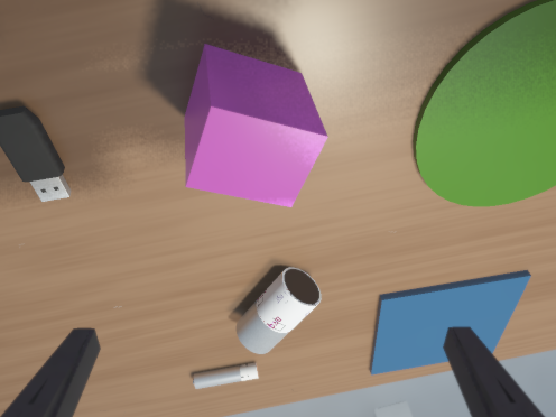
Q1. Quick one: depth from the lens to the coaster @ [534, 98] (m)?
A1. 0.202 meters

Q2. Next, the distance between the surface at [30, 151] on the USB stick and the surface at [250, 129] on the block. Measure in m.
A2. 0.094 meters

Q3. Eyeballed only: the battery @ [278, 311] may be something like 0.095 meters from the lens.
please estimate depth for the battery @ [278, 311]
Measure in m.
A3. 0.246 meters

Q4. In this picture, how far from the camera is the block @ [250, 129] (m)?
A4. 0.143 meters

